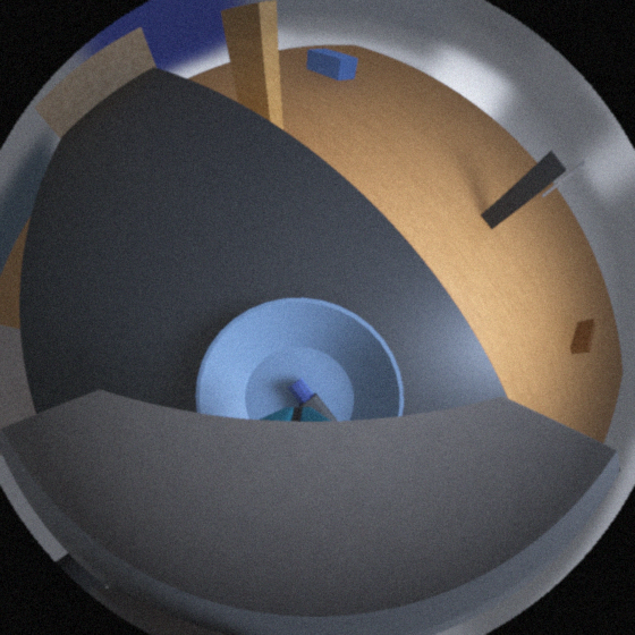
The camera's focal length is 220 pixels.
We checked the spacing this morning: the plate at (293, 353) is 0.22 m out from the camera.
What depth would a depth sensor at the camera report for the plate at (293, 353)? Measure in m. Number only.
0.22
